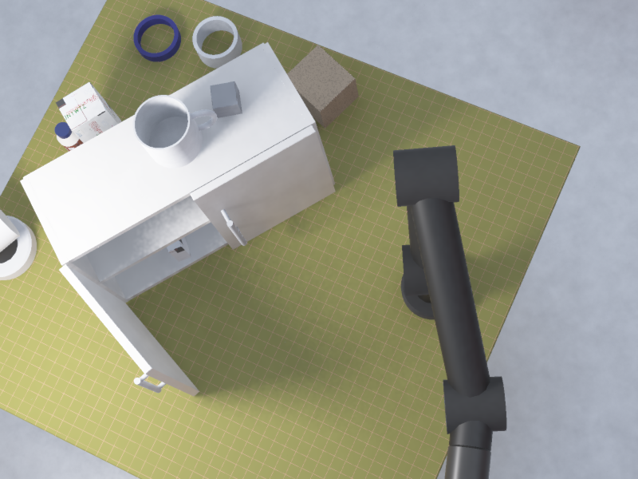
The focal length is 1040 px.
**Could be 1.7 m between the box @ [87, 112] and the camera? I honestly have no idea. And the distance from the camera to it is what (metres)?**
About 1.89 m.

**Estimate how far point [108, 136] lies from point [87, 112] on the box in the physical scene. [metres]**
About 0.2 m.

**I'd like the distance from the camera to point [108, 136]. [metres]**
About 1.72 m.

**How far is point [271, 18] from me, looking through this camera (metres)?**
About 3.09 m.

